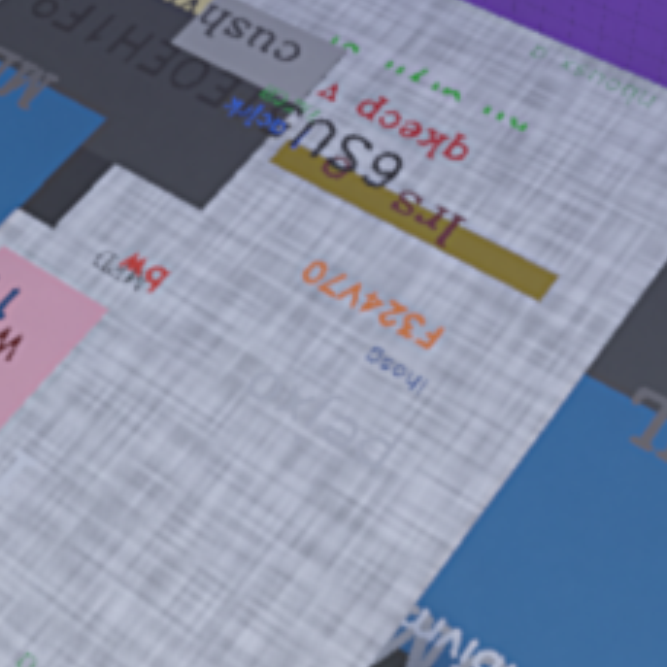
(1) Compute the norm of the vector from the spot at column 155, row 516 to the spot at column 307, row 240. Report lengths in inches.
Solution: 4.3 inches.
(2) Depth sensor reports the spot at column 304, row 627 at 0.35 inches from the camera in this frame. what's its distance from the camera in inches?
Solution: I think there's been a mix-up: it looks like 14.2 inches, not 0.35 inches.
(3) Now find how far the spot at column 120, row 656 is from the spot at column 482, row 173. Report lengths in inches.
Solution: 7.9 inches.
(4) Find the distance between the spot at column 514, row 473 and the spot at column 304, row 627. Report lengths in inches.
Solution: 3.1 inches.
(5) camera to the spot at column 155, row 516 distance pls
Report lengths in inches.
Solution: 15.1 inches.
